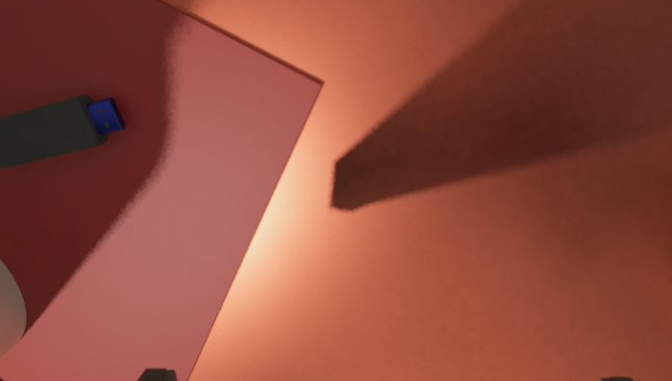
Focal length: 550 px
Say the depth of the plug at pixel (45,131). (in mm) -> 136mm
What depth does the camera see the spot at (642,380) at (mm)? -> 139mm
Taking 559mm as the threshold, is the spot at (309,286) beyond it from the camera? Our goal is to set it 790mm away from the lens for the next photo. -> nope
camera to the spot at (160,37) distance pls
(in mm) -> 125mm
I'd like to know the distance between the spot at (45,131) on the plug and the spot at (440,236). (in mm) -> 101mm
